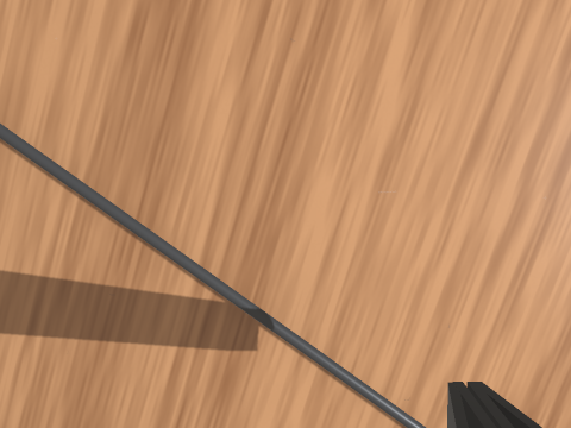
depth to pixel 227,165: 15.3 cm
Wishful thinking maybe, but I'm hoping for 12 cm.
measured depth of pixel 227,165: 15.3 cm
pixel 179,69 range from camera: 15 cm
